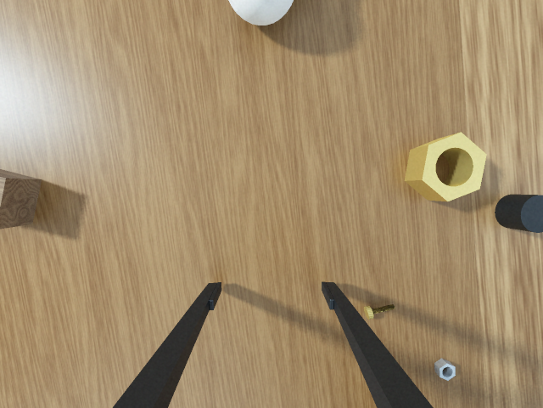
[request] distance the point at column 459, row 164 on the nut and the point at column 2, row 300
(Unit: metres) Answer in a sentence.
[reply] The 3D distance between the point at column 459, row 164 on the nut and the point at column 2, row 300 comes to 0.275 m.
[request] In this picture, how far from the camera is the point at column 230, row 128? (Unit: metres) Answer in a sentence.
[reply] The range from the camera to the point at column 230, row 128 is 0.144 m.
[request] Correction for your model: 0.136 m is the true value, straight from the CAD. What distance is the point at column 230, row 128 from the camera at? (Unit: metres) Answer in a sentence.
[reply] Seen from the camera, the point at column 230, row 128 lies at a depth of 0.136 m.
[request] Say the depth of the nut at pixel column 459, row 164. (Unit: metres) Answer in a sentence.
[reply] In camera coordinates, the nut at pixel column 459, row 164 has a depth of 0.134 m.
